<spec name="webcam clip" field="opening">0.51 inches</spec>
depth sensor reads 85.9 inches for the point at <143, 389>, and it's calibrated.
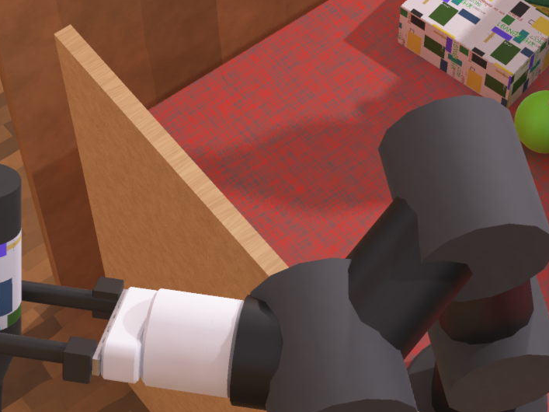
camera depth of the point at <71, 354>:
45.5 inches
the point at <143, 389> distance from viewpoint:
85.9 inches
